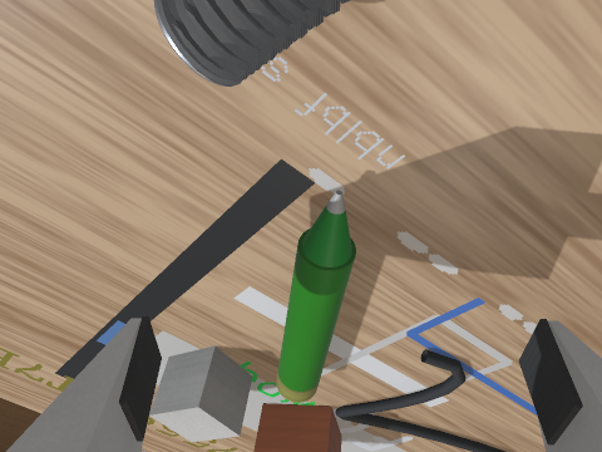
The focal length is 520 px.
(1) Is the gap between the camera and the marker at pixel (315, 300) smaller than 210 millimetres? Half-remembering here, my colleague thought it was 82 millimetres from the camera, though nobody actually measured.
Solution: Yes
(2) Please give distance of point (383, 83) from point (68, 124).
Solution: About 80 millimetres
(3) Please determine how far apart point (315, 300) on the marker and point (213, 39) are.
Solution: About 88 millimetres
